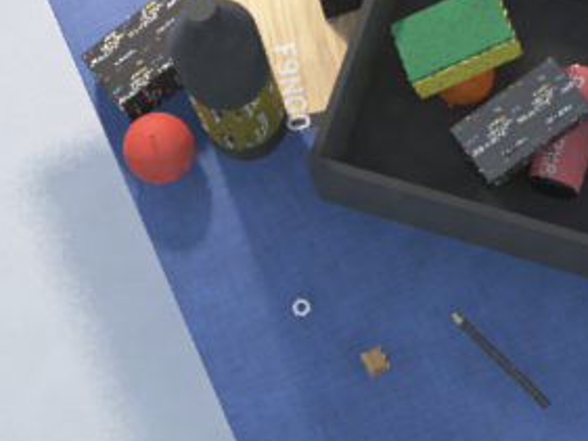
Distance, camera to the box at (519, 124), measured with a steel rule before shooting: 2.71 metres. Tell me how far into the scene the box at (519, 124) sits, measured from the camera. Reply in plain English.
Along the camera's viewing axis, the box at (519, 124) is 2.71 metres out.
